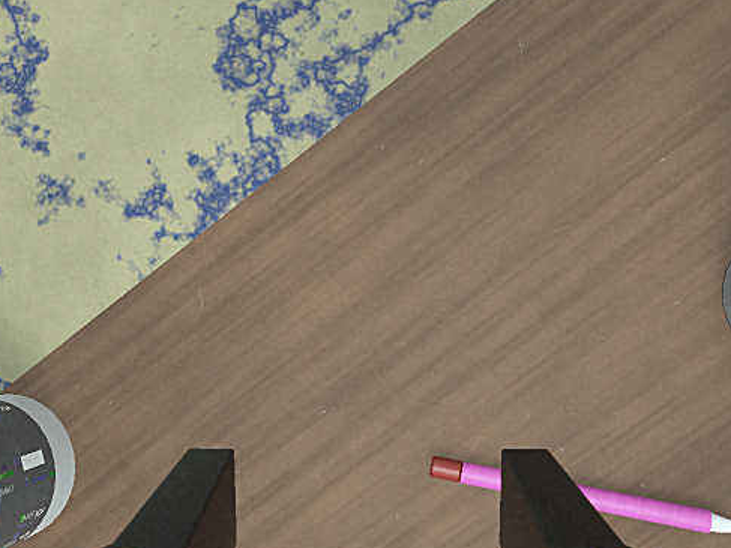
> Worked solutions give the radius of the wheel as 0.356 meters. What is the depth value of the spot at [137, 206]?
about 0.313 meters
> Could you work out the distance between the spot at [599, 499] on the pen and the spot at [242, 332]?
about 0.156 meters
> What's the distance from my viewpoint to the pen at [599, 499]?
about 0.273 meters
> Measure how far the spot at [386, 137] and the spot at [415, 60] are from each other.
about 0.034 meters
